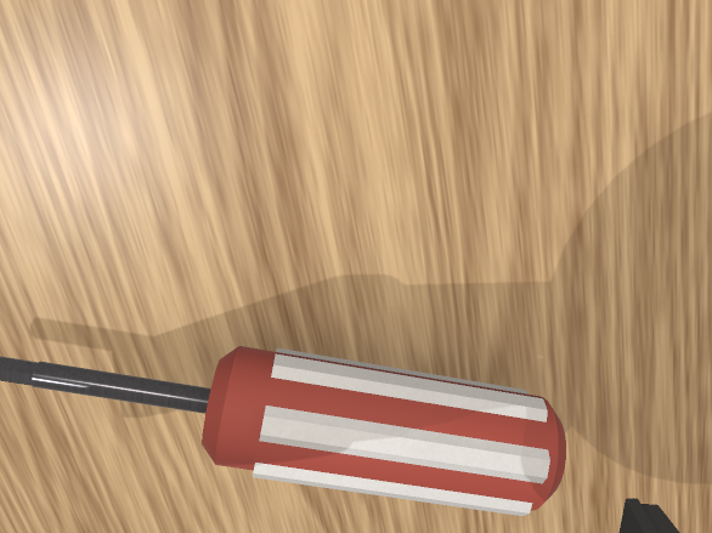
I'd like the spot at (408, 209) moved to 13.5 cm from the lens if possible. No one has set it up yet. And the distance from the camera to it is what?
11.9 cm

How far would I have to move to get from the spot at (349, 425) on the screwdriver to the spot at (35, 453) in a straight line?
7.3 cm

